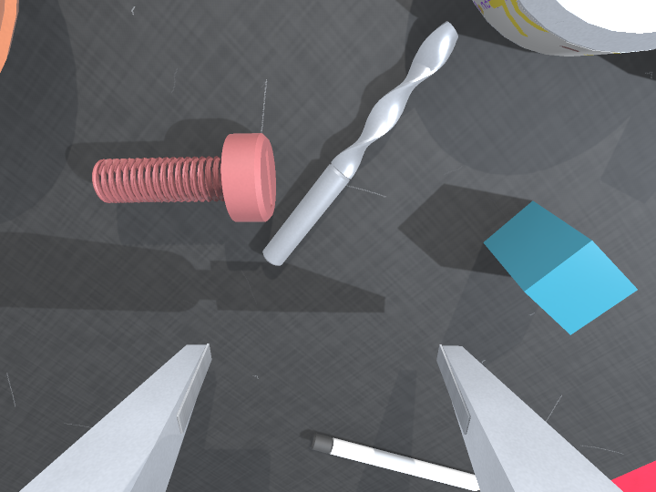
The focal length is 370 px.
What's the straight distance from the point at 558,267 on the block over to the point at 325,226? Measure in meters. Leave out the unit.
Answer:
0.084
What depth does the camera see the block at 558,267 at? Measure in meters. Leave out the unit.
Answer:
0.116
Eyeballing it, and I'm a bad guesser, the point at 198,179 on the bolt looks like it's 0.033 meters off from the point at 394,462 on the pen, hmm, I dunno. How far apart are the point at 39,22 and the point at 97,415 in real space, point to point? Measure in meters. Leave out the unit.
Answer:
0.19
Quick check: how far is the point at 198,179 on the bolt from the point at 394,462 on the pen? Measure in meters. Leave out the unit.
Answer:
0.181
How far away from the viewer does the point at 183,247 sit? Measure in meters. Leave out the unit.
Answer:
0.16
